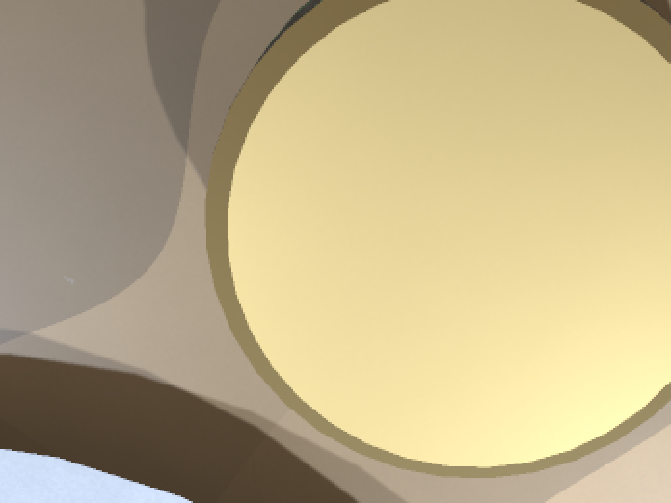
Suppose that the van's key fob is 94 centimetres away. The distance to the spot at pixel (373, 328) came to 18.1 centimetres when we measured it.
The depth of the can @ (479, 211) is 17.5 centimetres.
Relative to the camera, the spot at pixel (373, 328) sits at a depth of 18.1 centimetres.
